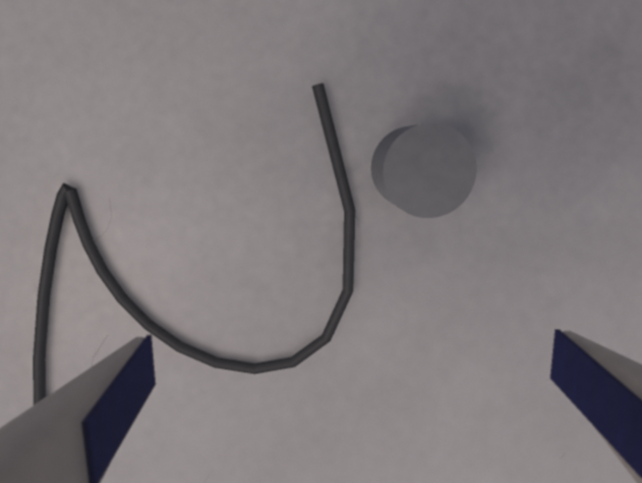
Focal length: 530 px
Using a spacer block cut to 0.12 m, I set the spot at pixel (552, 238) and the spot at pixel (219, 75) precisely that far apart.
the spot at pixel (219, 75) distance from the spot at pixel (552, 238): 0.12 m
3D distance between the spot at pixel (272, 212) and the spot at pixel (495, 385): 0.098 m
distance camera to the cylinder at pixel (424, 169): 0.145 m
